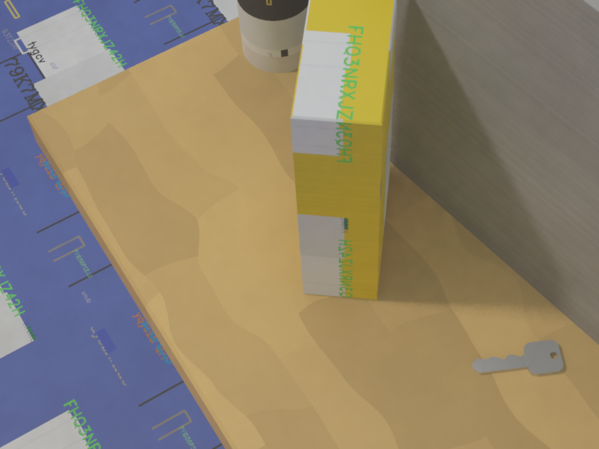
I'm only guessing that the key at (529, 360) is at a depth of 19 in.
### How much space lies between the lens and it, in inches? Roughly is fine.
Maybe 25 in.

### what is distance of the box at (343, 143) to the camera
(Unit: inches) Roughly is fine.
21 in or so.

